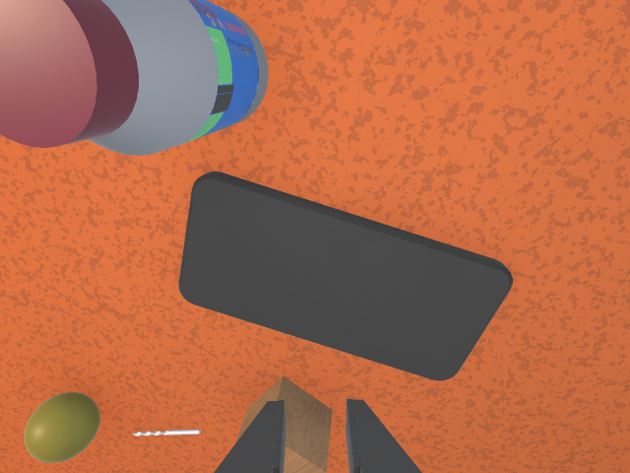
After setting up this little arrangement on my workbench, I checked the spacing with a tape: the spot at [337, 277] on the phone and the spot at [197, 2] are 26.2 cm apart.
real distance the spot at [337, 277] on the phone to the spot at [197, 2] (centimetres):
26.2
